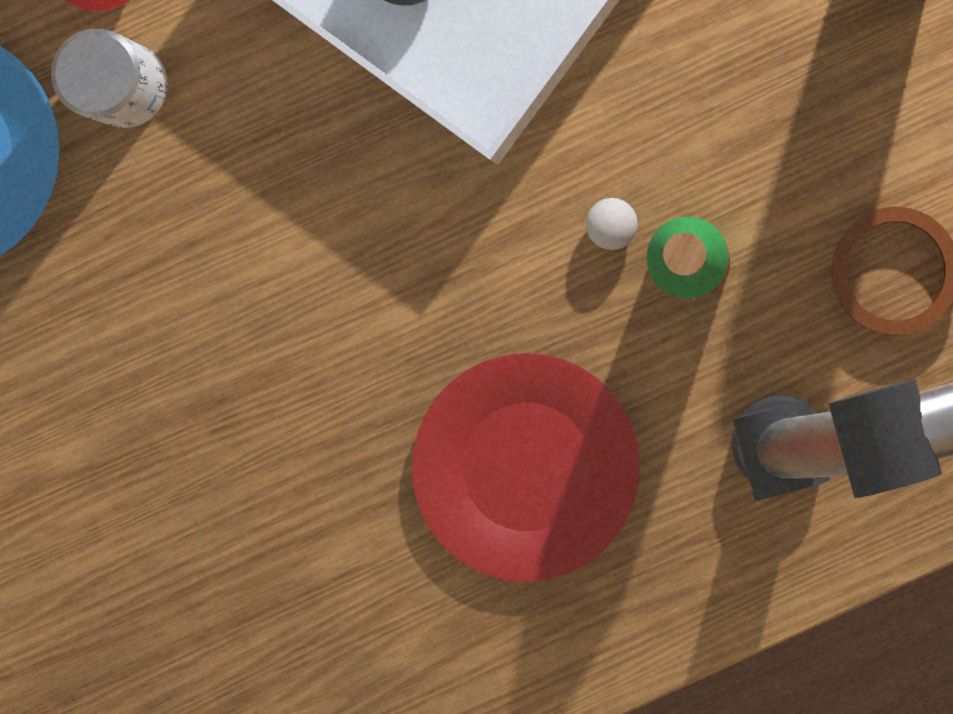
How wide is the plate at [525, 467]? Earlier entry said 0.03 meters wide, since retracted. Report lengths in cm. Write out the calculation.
Distance ≈ 255.3 cm
Edges: (445, 548), (605, 387)
Size in pixels = sqrt((605 - 445)^2 + (548 - 387)^2) = 227 px
Focal length ≈ 3330 px
Actual size = distance * size in pixels / focal length = 255.3 * 227 / 3330 = 17.4 cm
